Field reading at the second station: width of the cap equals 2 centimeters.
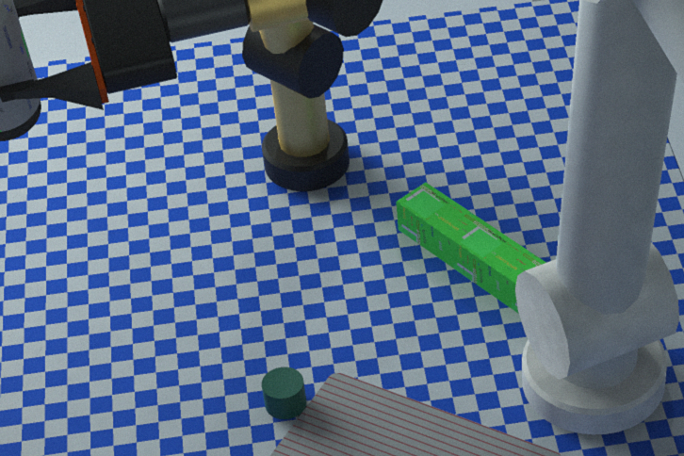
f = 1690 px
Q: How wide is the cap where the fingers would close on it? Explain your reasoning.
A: True size: about 2.0 cm (as stated)
No estimate is needed, so the answer is 2.0 cm.
